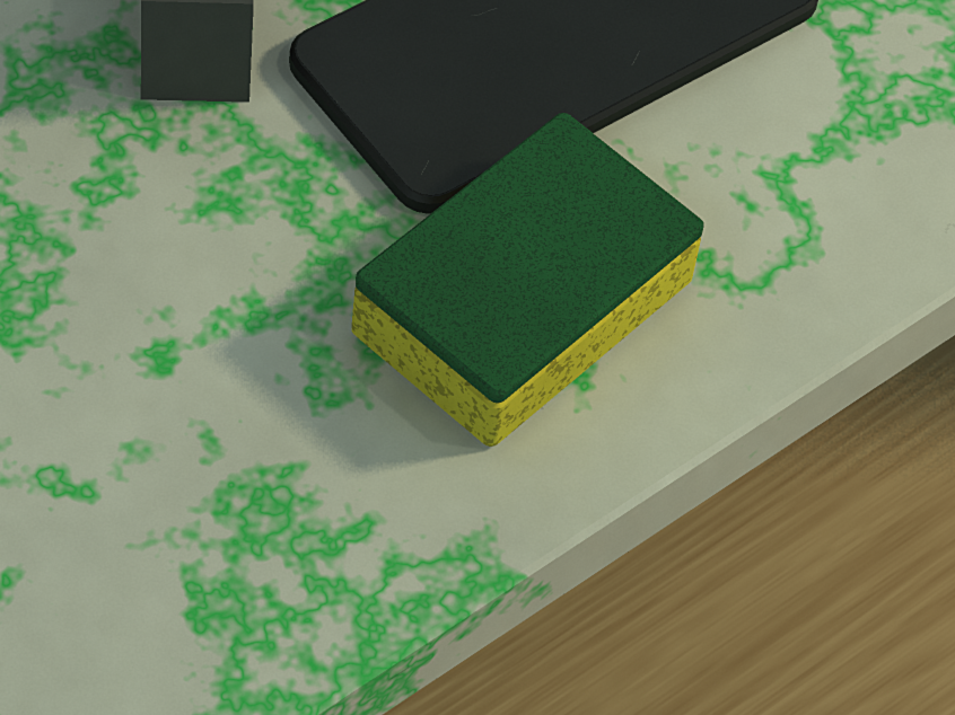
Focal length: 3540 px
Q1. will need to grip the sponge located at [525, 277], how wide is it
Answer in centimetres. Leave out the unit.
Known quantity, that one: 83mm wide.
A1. 8.3

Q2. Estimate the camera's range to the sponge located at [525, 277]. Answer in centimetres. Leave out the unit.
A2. 133.8

